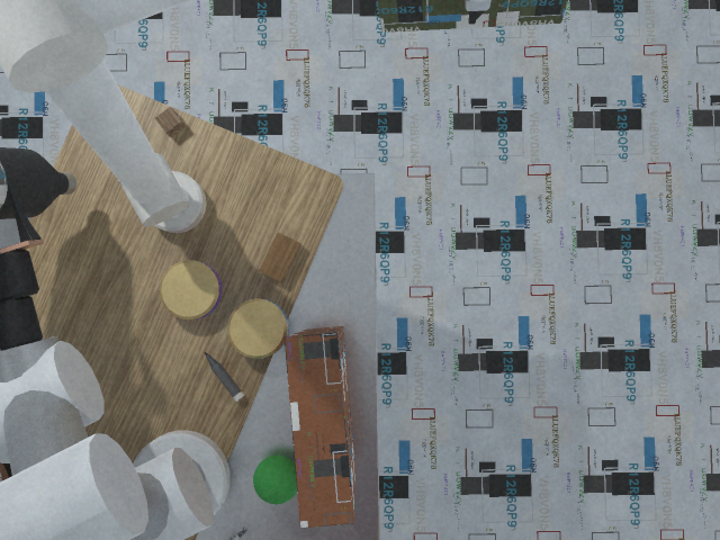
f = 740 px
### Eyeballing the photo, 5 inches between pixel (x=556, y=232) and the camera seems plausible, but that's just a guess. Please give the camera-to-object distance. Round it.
Roughly 69 inches from the viewpoint.

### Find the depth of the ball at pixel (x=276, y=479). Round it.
About 40 inches.

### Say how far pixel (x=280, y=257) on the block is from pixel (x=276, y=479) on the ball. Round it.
Approximately 12 inches.

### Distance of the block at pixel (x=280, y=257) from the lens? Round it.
42 inches, roughly.

